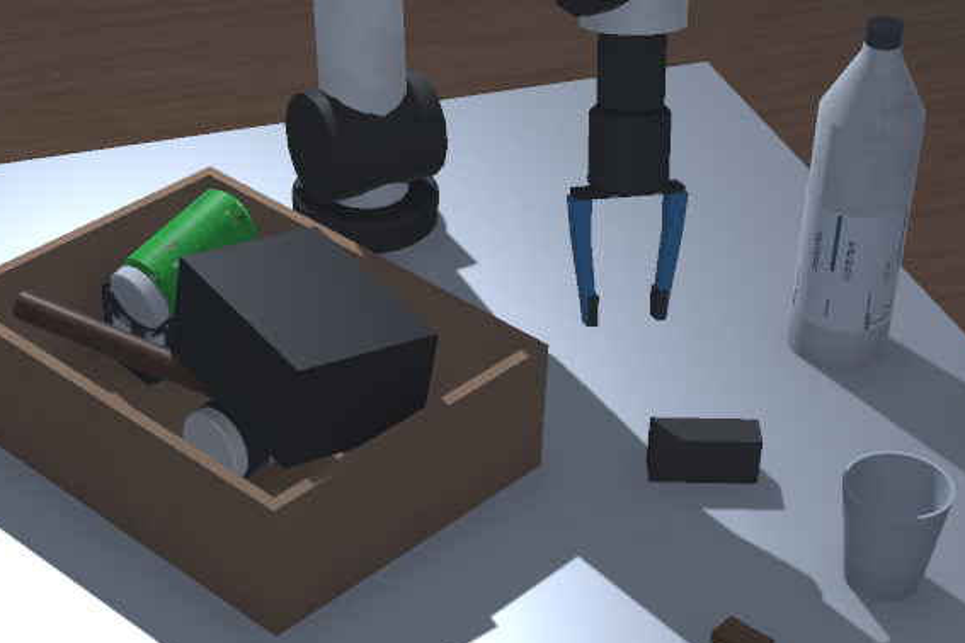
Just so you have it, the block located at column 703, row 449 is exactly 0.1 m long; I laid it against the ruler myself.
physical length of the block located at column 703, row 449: 0.1 m
